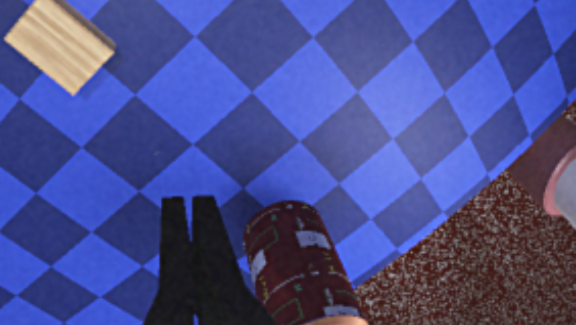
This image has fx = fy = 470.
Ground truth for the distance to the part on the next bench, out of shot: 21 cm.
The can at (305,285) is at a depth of 29 cm.
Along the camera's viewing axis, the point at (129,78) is 28 cm out.
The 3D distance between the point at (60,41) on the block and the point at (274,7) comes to 13 cm.
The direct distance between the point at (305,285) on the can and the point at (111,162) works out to 16 cm.
